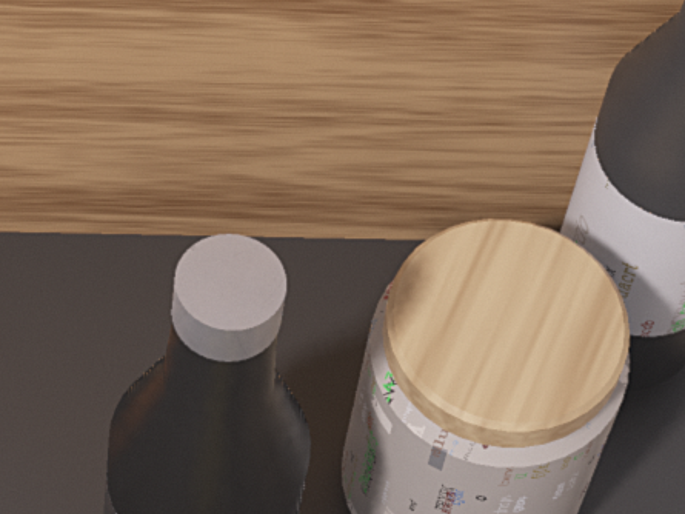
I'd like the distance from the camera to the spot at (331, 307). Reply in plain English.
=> I'd estimate 101.7 centimetres.
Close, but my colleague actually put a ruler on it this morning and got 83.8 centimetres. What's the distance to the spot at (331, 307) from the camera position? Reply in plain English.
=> It's 83.8 centimetres away.
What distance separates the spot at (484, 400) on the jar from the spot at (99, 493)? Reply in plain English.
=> 13.7 centimetres
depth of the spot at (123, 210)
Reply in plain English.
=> The depth is 83.2 centimetres.
